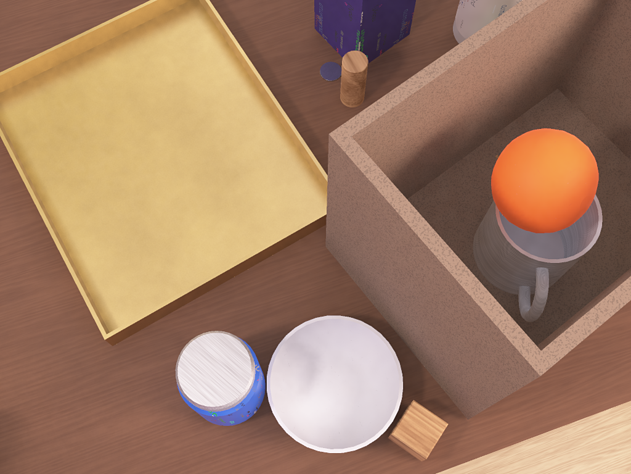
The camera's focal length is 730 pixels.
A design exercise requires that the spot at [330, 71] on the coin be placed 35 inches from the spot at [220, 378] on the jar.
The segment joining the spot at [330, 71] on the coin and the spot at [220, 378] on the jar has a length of 14 inches.
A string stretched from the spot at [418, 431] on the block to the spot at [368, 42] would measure 15 inches.
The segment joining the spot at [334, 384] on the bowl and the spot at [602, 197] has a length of 12 inches.
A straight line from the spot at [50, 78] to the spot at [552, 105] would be 20 inches long.
